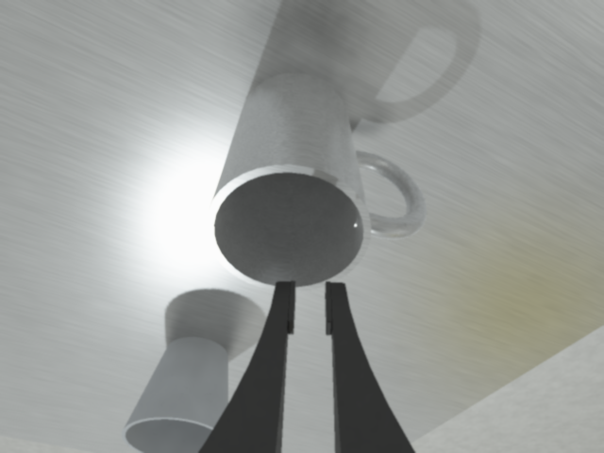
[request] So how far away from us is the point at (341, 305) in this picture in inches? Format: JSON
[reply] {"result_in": 4.8}
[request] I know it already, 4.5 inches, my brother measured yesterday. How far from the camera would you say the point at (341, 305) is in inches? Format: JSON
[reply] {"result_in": 4.5}
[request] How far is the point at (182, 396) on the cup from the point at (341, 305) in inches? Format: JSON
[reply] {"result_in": 9.1}
